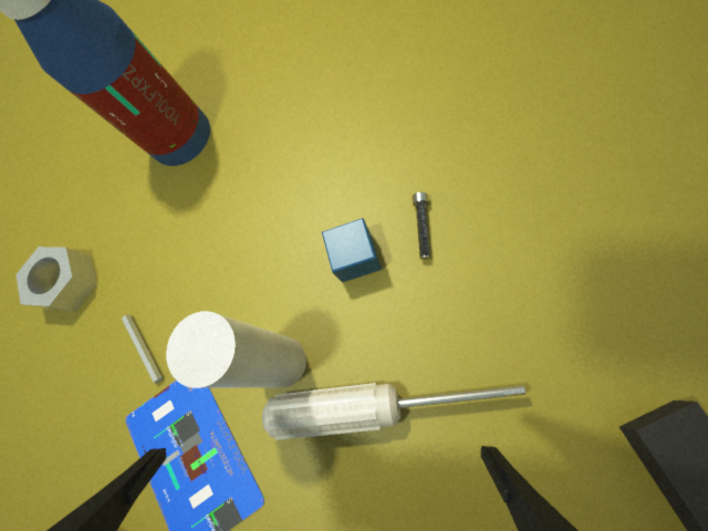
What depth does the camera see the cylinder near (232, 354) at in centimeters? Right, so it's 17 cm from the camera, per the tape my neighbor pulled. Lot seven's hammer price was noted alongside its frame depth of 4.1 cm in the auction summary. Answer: I'll go with the given 17 cm.
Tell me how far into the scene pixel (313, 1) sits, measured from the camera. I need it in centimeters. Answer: The camera is 34.4 cm from pixel (313, 1).
